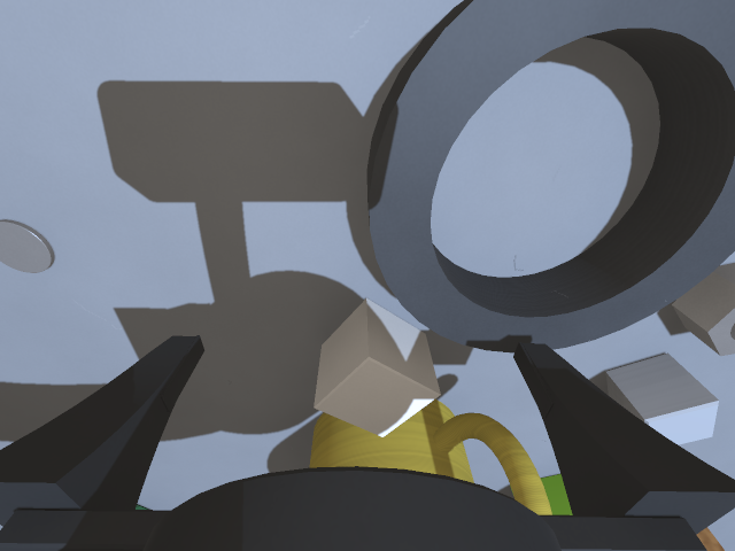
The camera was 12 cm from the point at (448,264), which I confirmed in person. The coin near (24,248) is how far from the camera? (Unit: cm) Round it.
12 cm
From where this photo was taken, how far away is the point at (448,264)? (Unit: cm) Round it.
12 cm
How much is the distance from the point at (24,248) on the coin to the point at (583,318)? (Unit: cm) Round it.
20 cm
